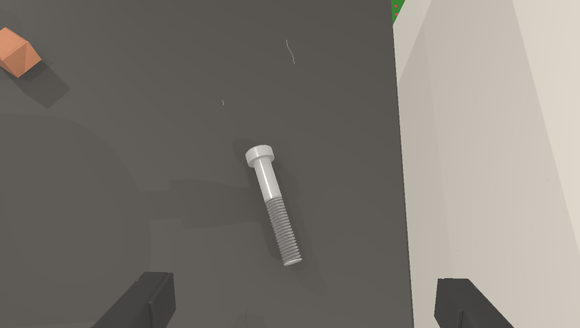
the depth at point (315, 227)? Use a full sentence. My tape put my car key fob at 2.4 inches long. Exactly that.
Measured from the camera, point (315, 227) is 8 inches away.
